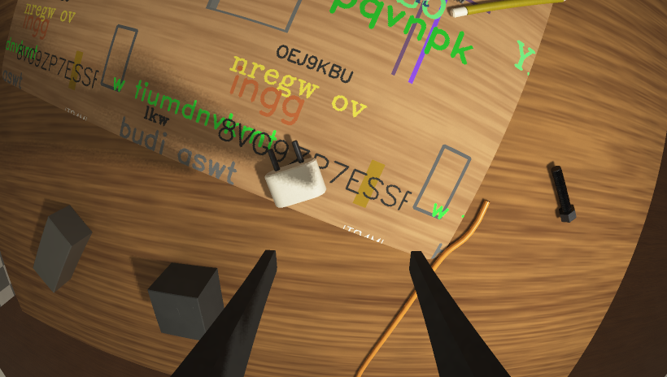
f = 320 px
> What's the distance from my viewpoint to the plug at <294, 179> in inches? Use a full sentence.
The plug at <294, 179> has a depth from the camera of 8.6 inches.
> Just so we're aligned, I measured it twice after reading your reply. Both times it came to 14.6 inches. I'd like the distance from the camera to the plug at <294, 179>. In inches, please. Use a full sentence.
Relative to the camera, the plug at <294, 179> sits at a depth of 14.6 inches.
